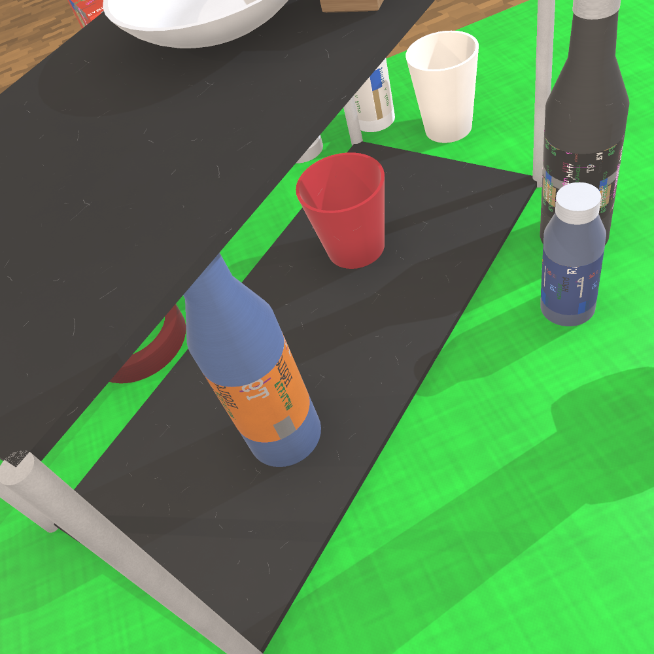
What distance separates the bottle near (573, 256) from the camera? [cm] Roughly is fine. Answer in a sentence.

I'd say 50cm.

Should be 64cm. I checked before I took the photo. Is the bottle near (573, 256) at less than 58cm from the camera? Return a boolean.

False

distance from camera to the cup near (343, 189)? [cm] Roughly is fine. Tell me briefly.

83cm.

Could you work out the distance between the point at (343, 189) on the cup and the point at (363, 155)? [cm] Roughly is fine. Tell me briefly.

6cm

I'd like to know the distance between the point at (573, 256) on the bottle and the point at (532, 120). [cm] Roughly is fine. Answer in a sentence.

It comes to 38cm.

